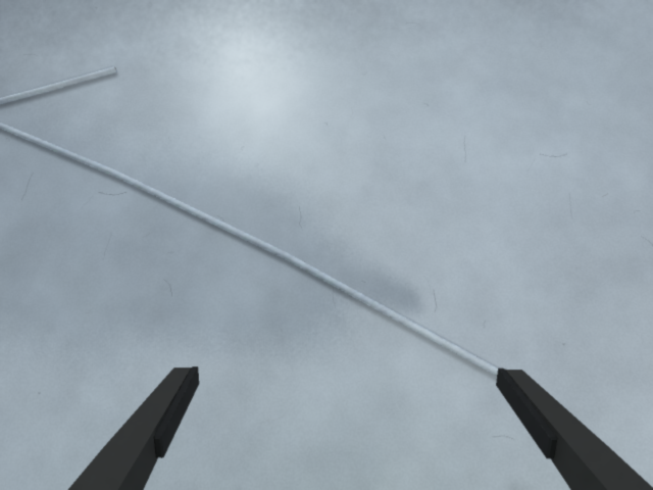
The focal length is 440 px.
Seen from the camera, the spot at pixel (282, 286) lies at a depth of 19.7 cm.
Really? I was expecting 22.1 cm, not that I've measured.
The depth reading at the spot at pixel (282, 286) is 19.7 cm.
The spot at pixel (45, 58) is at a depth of 24.9 cm.
